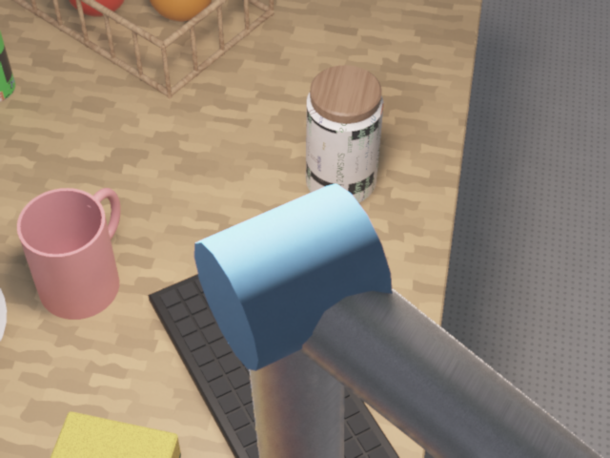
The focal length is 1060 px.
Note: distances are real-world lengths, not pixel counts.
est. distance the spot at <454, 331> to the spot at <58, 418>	0.932m
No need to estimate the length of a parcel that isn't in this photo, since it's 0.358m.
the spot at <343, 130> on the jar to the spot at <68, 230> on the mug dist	0.296m
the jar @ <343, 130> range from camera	1.049m
